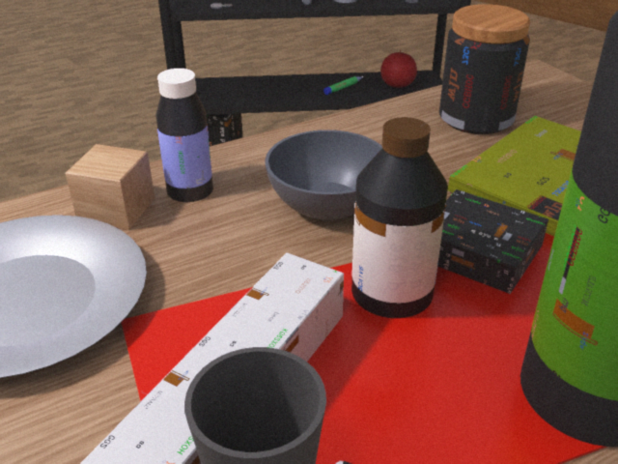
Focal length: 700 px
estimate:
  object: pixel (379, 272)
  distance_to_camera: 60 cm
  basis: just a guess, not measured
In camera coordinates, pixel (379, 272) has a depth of 48 cm.
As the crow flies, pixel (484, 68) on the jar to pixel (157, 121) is 32 cm.
